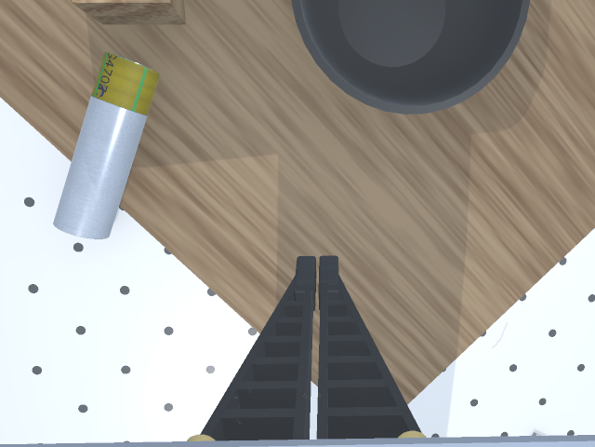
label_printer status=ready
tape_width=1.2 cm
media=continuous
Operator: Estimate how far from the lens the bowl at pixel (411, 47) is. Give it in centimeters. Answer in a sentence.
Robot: Measured from the camera, the bowl at pixel (411, 47) is 19.9 cm away.
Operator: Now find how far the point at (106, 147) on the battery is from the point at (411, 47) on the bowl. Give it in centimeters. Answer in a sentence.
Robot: A string stretched from the point at (411, 47) on the bowl to the point at (106, 147) on the battery would measure 13 cm.
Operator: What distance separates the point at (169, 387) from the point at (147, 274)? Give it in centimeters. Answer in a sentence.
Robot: The direct distance between the point at (169, 387) and the point at (147, 274) works out to 5.5 cm.
